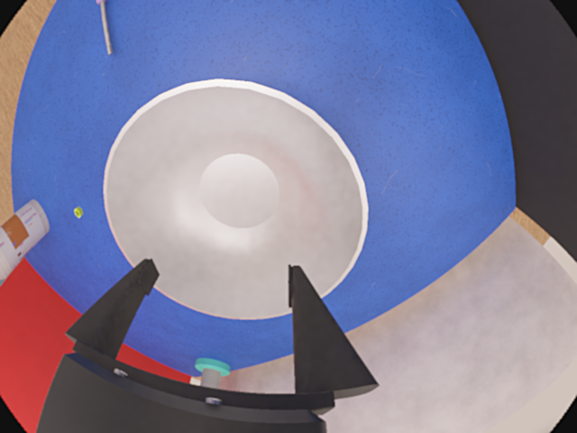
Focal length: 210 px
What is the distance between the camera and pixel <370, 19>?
10.9cm.
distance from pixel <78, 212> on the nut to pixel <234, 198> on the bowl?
23.1cm.
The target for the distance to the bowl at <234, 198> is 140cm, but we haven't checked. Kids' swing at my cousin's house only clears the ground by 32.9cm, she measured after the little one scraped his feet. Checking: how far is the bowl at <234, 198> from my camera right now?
18.7cm.
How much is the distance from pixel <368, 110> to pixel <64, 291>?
72.9cm.
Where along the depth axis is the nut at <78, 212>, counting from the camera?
18.2cm.
